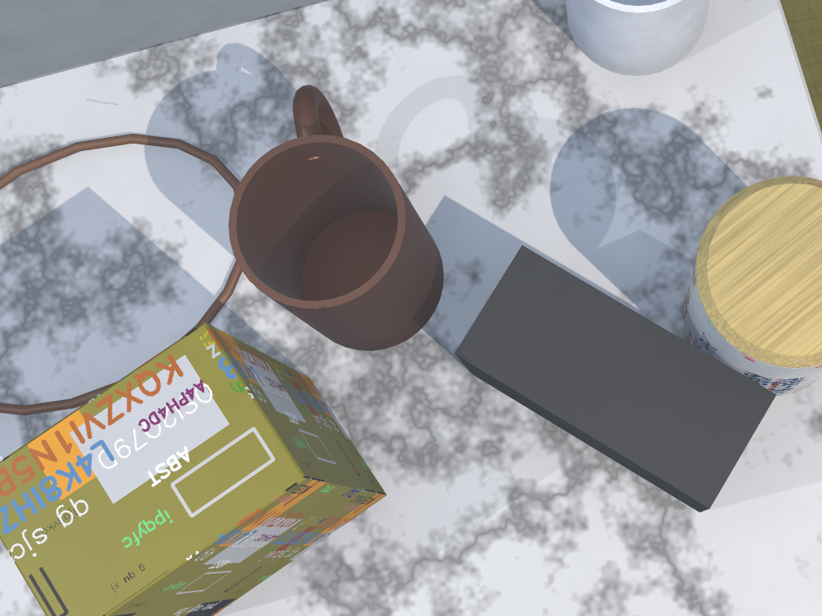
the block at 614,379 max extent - 0.119 metres
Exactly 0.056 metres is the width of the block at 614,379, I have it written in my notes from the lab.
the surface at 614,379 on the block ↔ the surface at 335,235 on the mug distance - 0.164 metres
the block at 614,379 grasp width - 0.056 metres
